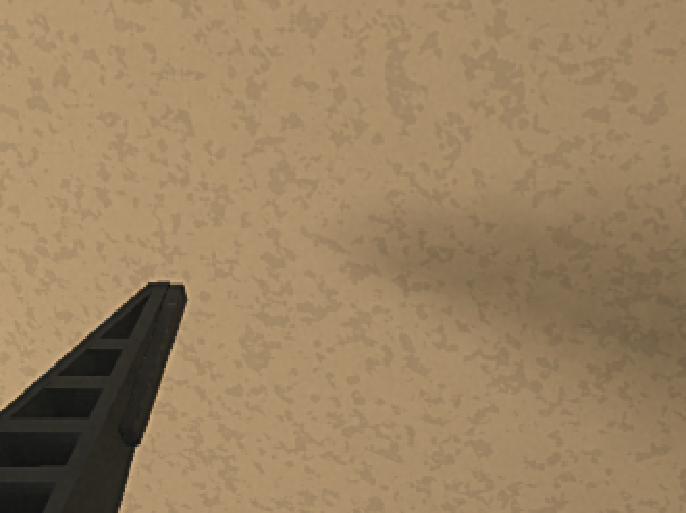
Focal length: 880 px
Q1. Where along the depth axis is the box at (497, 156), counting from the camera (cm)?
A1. 15.4cm

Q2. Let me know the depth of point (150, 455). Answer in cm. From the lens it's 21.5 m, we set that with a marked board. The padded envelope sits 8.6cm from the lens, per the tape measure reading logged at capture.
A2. About 21.5cm, going by the photo. Is 21.5 m a typo?

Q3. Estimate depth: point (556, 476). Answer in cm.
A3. 18.2cm

